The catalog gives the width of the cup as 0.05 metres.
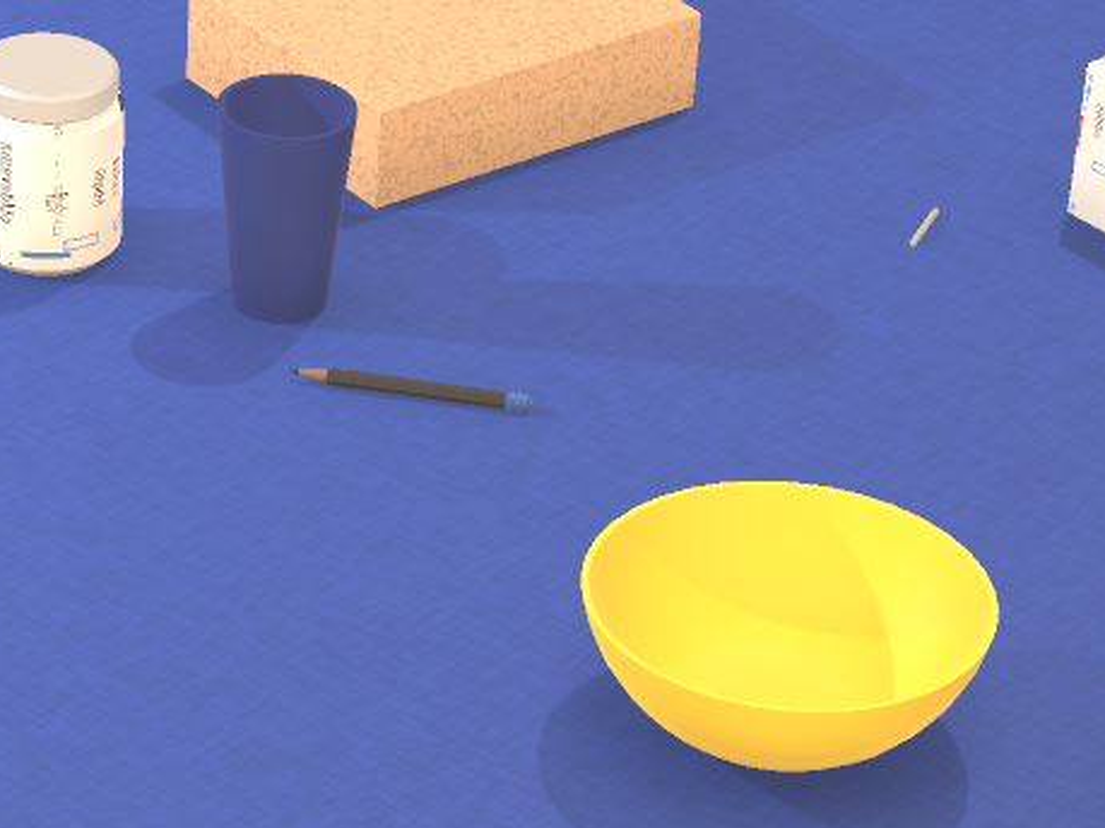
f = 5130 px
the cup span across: 0.05 metres
